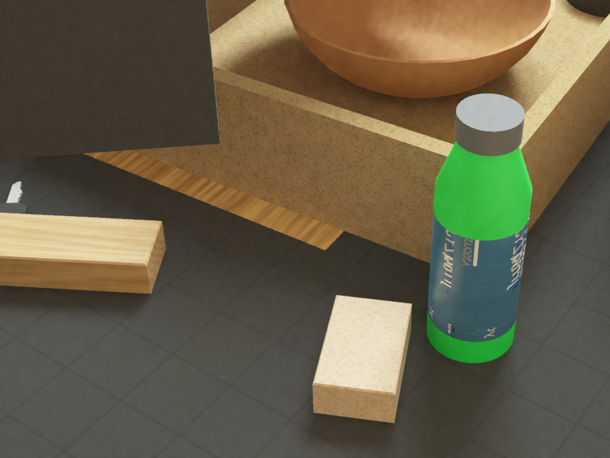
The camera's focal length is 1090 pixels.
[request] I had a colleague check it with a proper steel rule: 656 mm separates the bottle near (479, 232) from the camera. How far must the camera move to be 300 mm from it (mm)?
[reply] It works out to 356 mm.
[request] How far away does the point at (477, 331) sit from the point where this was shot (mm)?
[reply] It's 709 mm away.
